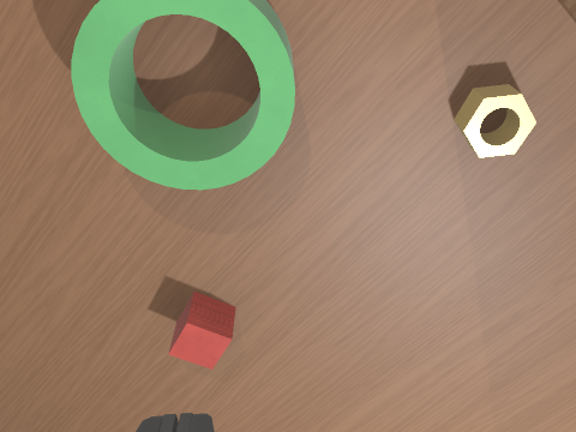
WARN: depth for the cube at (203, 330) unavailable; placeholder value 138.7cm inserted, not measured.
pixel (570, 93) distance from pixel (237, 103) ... 21cm
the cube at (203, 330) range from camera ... 36cm
